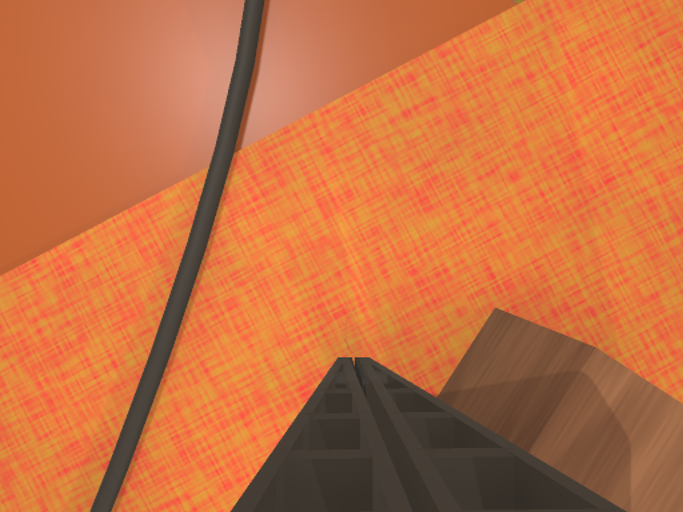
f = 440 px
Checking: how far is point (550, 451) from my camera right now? About 0.102 m.
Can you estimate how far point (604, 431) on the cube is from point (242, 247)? 0.112 m
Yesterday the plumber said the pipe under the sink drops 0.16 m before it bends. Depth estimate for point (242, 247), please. Roughly 0.15 m from the viewpoint.
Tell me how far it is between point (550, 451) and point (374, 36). The distance is about 0.134 m.
